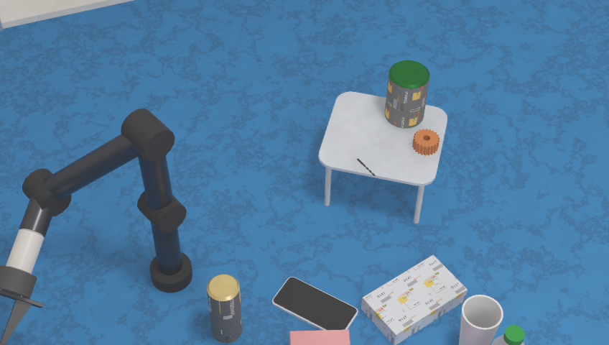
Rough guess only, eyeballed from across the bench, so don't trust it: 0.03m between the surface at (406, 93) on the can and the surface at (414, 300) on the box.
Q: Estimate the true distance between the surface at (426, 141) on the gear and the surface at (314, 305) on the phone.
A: As the crow flies, the surface at (426, 141) on the gear to the surface at (314, 305) on the phone is 0.36m.
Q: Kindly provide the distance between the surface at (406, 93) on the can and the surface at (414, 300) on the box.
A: Between the surface at (406, 93) on the can and the surface at (414, 300) on the box, the distance is 0.37m.
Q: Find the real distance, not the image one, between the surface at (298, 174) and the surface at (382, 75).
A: Between the surface at (298, 174) and the surface at (382, 75), the distance is 0.34m.
